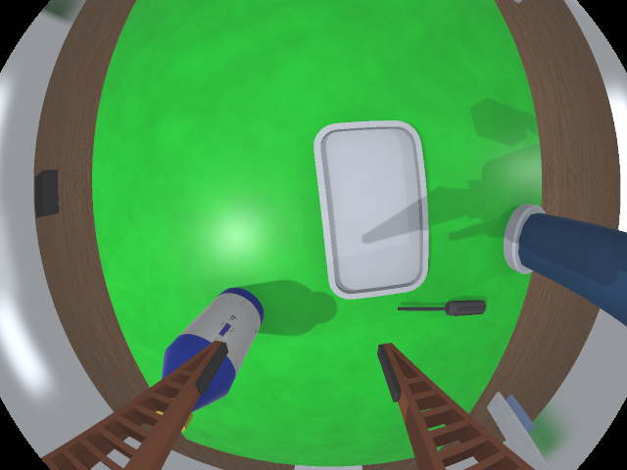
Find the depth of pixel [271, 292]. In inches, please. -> 8.9
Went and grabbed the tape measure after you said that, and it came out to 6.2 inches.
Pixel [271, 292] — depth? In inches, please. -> 6.2
